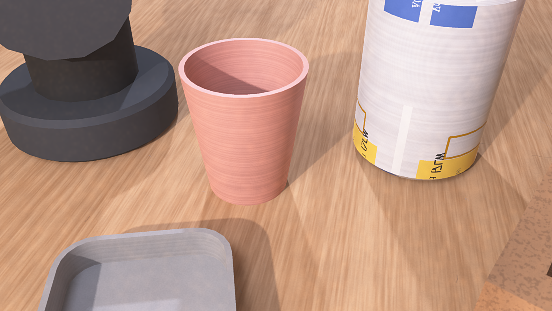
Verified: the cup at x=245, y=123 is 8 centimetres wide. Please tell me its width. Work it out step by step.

Actual size ~ 8.0 cm (given)
No estimate is needed, so the answer is 8.0 cm.
